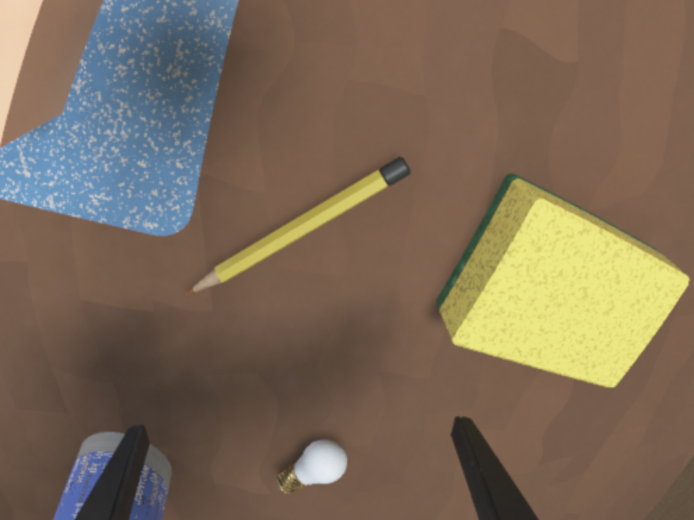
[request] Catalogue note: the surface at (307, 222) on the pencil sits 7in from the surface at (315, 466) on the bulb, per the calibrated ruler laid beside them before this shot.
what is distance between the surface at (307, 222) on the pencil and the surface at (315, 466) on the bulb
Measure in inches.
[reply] 7in
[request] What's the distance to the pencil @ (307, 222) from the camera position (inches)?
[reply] Depth: 10in.
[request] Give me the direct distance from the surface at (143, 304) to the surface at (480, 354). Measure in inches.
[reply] 9in
